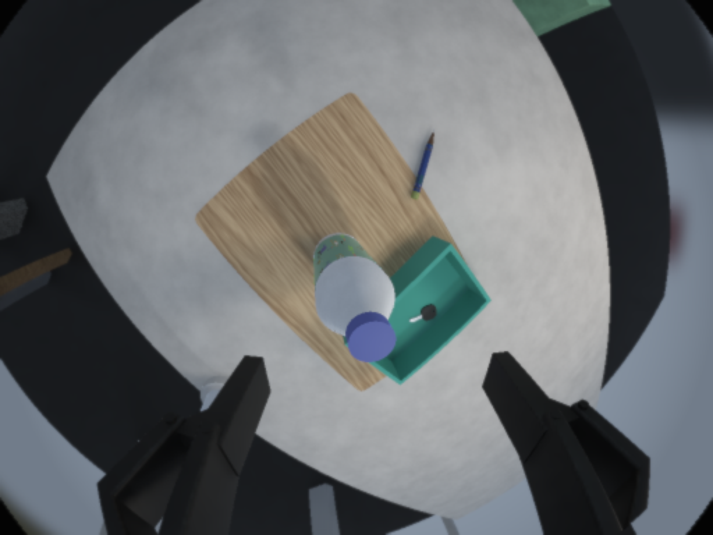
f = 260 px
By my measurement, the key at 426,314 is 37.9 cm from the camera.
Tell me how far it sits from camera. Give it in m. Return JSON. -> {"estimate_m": 0.379}
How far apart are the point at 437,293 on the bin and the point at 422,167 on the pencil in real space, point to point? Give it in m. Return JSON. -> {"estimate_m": 0.18}
